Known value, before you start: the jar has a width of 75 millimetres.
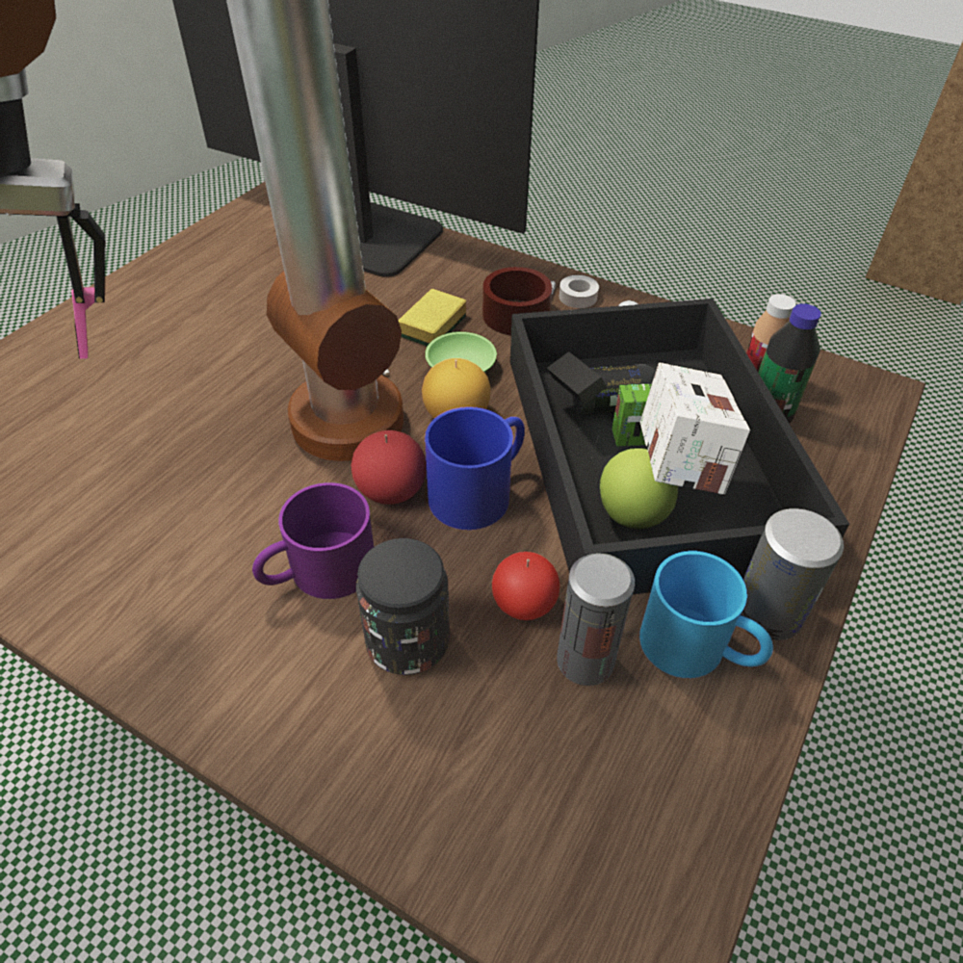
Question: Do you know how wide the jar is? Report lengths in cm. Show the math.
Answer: Physical size: about 7.5 cm (as stated)
So the width is 7.5 cm.
